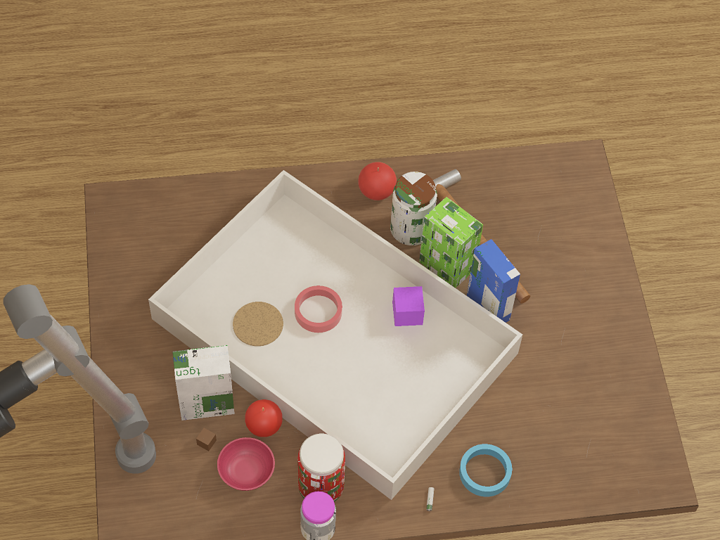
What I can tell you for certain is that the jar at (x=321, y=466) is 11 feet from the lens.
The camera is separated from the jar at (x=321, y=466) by 11 feet.
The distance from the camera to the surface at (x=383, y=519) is 11.4 feet.
